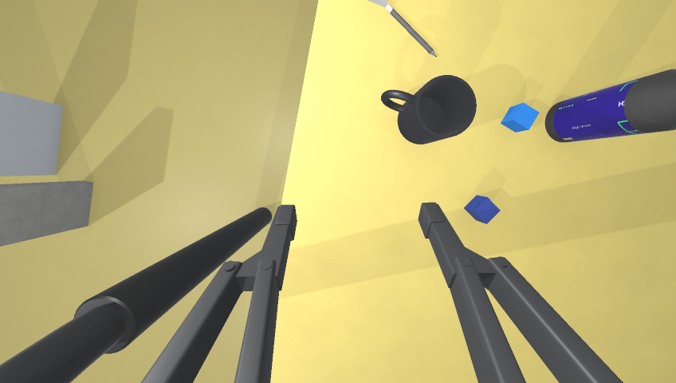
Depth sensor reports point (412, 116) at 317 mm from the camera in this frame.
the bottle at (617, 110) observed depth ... 292 mm
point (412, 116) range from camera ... 317 mm
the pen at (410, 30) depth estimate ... 368 mm
